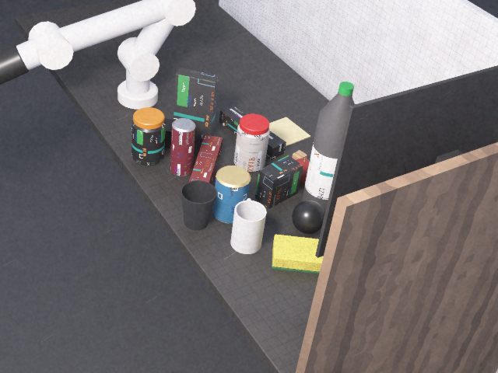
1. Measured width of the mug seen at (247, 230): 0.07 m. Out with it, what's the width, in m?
0.07 m
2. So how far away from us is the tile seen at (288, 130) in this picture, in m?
2.08 m
